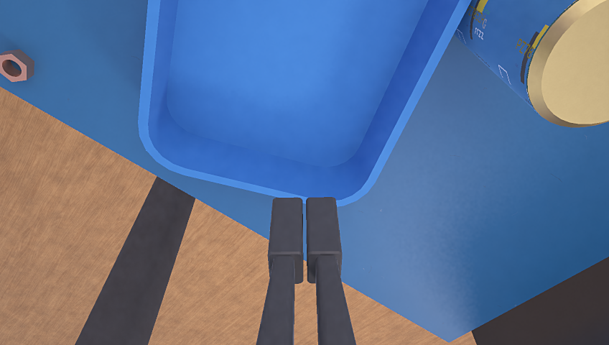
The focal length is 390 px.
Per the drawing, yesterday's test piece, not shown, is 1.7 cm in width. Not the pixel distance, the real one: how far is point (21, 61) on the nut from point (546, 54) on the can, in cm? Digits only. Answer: 32
